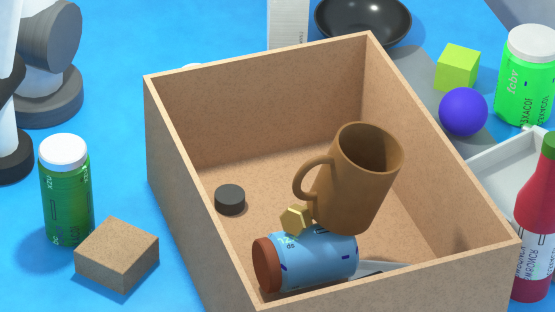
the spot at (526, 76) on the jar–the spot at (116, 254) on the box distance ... 0.6 m
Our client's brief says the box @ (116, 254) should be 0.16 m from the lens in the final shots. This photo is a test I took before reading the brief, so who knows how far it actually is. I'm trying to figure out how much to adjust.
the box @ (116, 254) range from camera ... 1.54 m
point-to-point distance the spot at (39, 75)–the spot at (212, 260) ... 0.44 m
